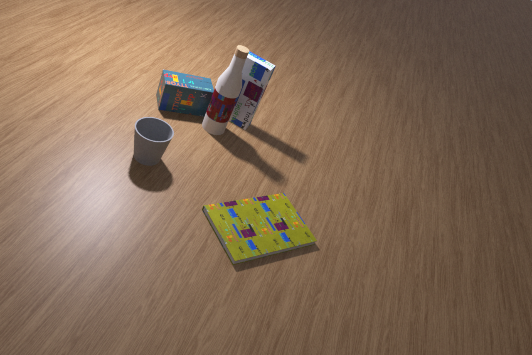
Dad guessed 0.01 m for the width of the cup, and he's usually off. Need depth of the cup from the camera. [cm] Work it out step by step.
Physical span ≈ 7.3 cm
Endpoints: (134, 140), (169, 142)
Span in the image = √((169 - 134)² + (142 - 140)²) = 35 px
Focal length ≈ 480 px
Depth = focal length × physical span / span in the image = 480 × 7.3 / 35 = 100.1 cm
